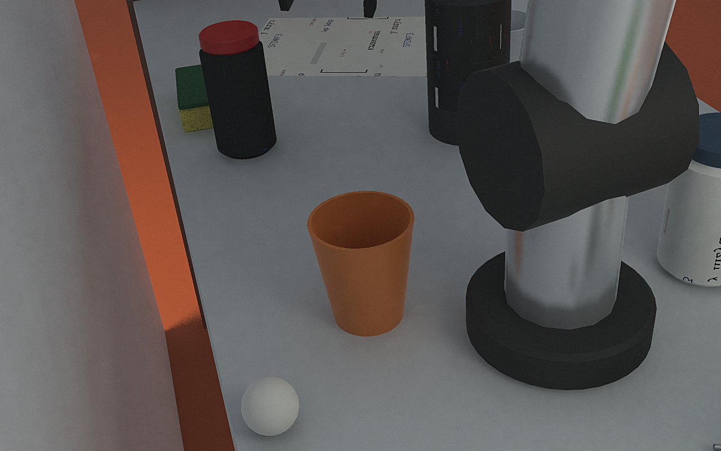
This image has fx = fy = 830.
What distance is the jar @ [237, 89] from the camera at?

It's 85.7cm away.

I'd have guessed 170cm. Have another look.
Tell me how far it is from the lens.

Its depth is about 85.7cm.

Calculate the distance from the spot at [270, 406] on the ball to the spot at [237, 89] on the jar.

My estimate is 40.4cm.

